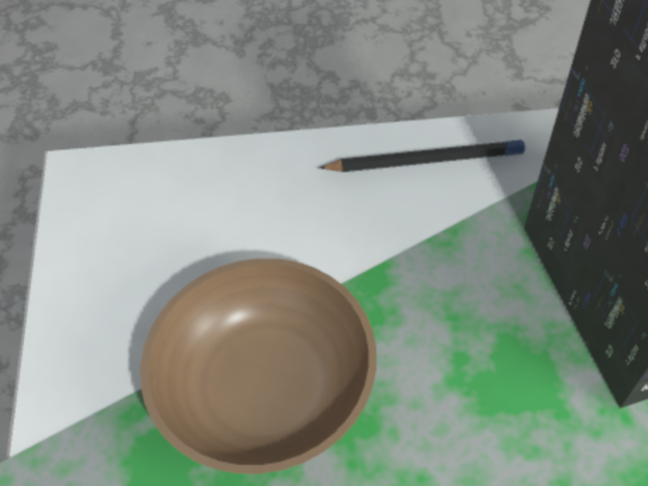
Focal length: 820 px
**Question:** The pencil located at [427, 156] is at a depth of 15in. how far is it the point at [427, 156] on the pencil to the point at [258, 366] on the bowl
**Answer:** approximately 5in

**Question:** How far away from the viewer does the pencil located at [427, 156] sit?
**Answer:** 15in

